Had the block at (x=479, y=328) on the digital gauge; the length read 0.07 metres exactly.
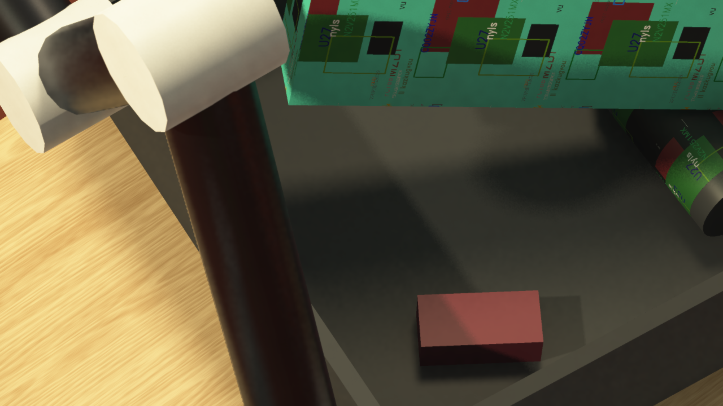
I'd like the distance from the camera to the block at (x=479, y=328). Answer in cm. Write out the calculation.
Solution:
True span = 7.0 cm, as given
Opposite edges: (417, 330), (541, 325)
Apparent span = √((541 − 417)² + (330 − 325)²) = 124 px
Focal length ≈ 2590 px
Depth = focal length × true span ÷ apparent span = 2590 × 7.0 ÷ 124 = 146.2 cm
